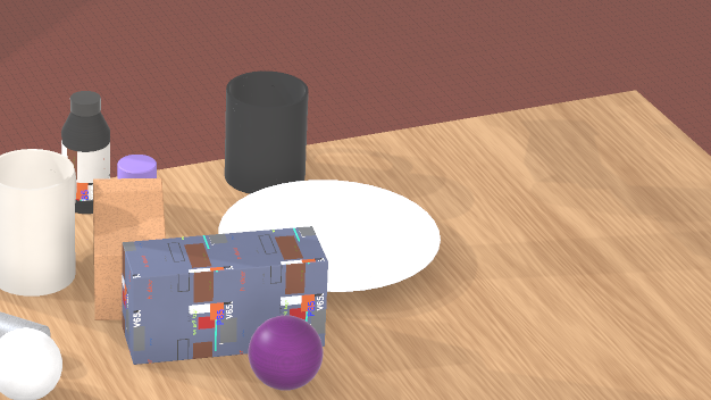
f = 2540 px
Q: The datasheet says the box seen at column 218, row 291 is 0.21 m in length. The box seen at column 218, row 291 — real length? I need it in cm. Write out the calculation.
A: Physical size = 21.0 cm (given)
There's nothing to calculate: the length is 21.0 cm.
